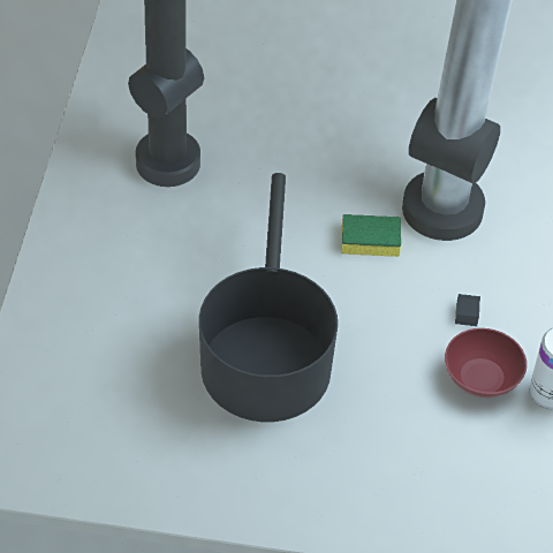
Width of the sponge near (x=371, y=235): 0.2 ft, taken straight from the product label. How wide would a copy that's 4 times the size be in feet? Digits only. 0.8
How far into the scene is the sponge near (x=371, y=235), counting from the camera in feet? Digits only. 7.7
